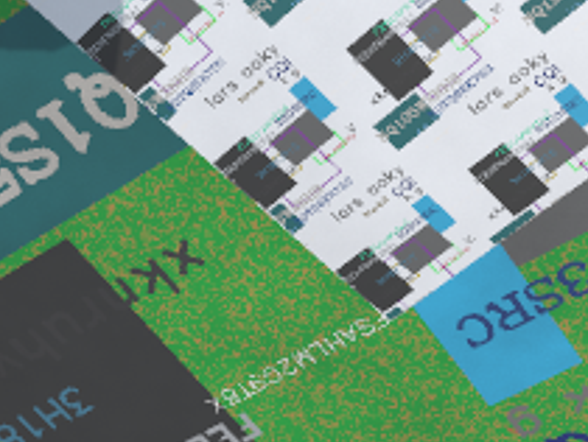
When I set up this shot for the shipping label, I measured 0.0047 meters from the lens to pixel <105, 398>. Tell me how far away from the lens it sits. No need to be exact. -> I think there's been a mix-up: it looks like 0.43 meters, not 0.0047 meters.
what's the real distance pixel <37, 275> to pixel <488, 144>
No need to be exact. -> 0.18 meters
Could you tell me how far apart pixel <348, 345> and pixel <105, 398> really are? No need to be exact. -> 0.1 meters
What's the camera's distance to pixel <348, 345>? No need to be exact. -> 0.42 meters
